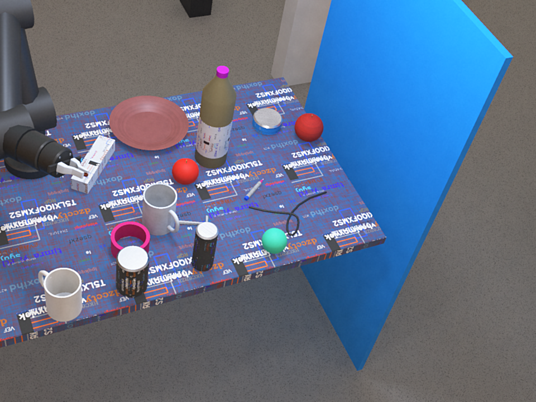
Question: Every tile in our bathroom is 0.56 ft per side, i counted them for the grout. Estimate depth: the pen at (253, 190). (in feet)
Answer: I'd say 7 ft.

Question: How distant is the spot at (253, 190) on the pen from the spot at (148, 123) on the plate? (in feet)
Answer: About 1.2 ft.

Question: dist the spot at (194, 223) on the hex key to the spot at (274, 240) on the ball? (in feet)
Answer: It comes to 0.7 ft.

